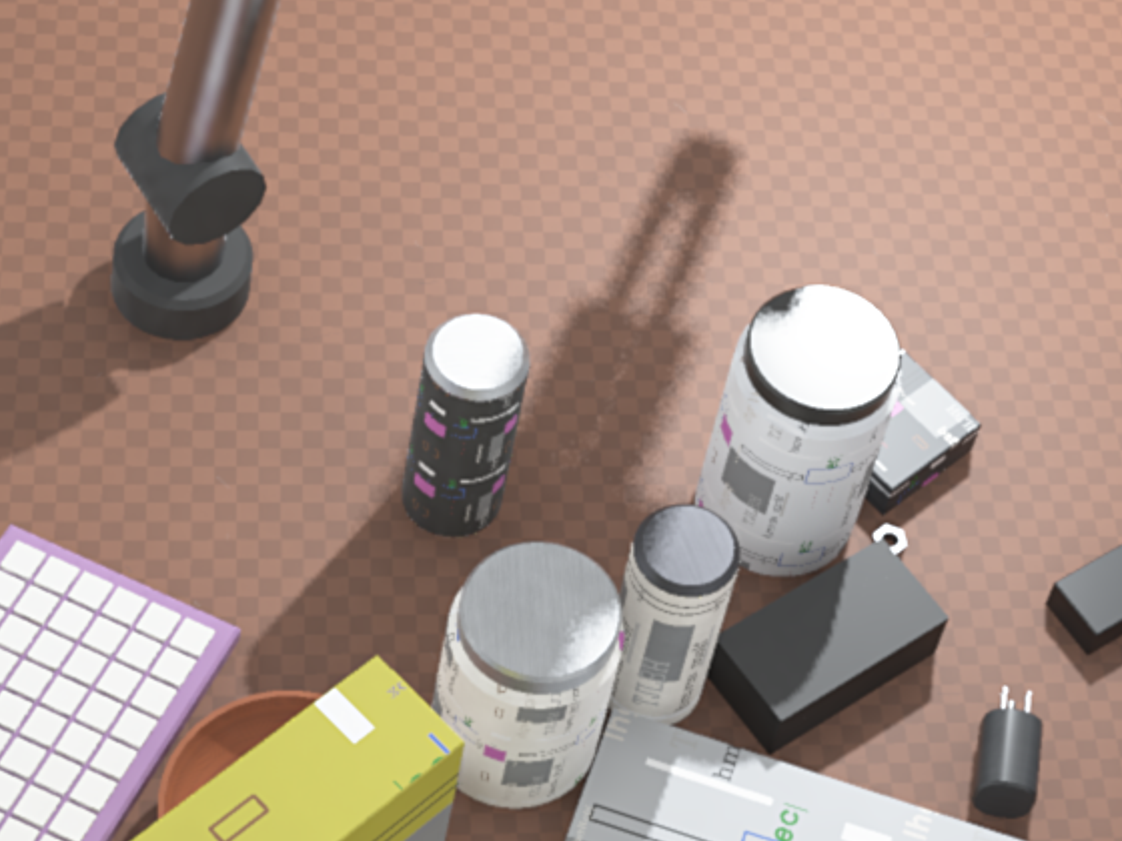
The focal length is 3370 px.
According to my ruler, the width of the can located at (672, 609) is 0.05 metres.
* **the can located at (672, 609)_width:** 0.05 metres.
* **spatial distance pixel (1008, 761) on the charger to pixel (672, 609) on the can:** 0.2 metres.
